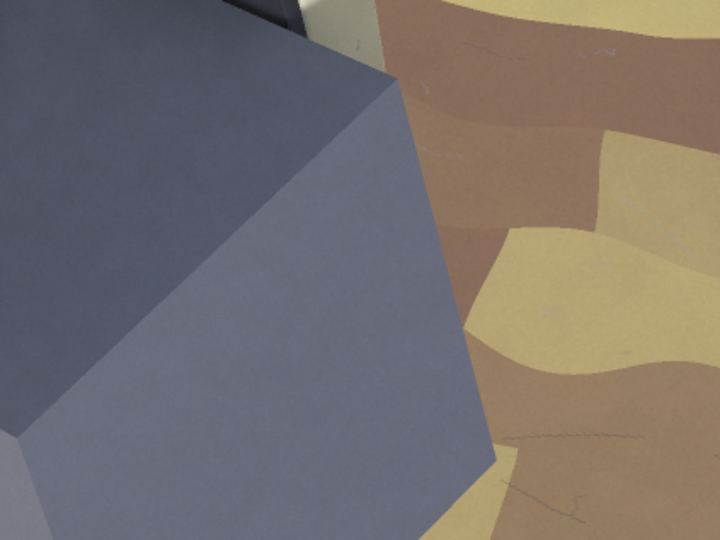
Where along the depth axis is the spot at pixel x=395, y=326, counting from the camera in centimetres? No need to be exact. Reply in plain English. 35 cm or so.
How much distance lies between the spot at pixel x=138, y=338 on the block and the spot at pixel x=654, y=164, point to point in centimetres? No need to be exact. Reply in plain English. Somewhere around 48 cm.
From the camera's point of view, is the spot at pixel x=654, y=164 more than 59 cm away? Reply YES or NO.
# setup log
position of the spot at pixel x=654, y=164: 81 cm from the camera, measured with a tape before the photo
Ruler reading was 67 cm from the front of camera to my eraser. YES
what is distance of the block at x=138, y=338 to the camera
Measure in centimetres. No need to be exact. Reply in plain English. It's 33 cm away.
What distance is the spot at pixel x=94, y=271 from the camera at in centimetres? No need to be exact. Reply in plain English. The camera is 33 cm from the spot at pixel x=94, y=271.
